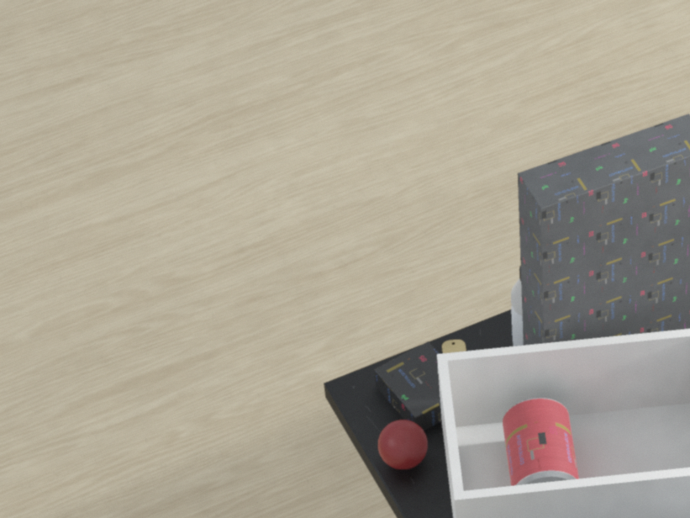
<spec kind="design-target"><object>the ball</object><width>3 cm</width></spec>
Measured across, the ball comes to 5 cm.
